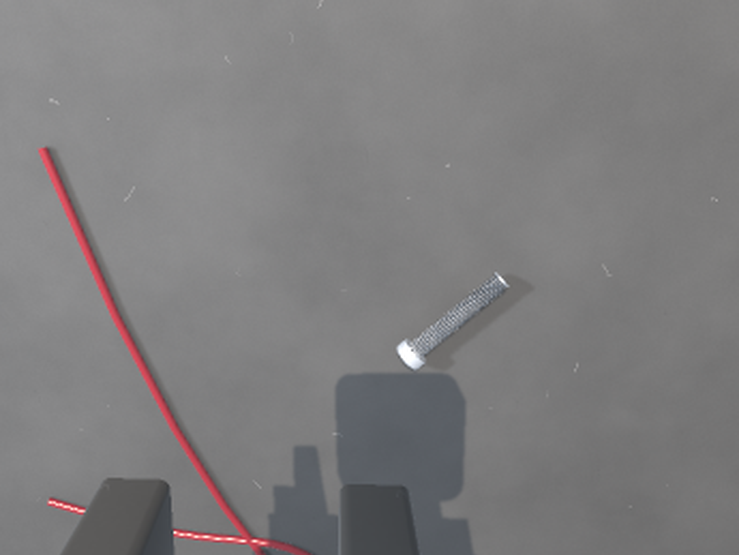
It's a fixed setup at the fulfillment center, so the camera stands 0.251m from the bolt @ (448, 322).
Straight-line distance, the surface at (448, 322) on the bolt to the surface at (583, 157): 0.082m.
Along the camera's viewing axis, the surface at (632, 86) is 0.231m out.
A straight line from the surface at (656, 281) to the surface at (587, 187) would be 0.051m long.
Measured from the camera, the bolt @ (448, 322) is 0.251m away.
